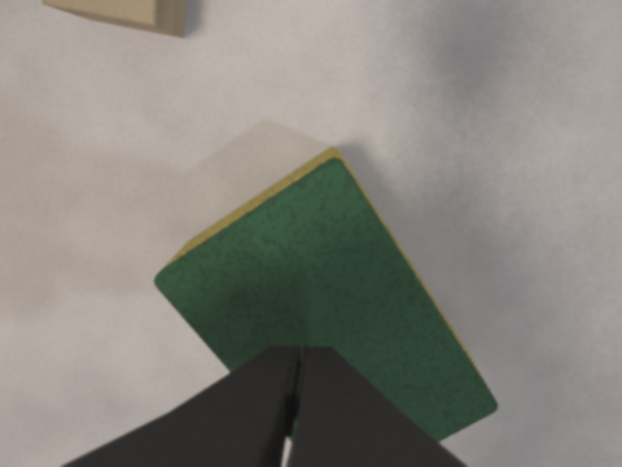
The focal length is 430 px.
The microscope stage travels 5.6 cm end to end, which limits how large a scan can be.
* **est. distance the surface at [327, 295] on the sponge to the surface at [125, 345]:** 8.7 cm
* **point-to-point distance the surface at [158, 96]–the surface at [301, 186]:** 5.9 cm
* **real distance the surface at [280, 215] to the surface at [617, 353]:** 14.4 cm
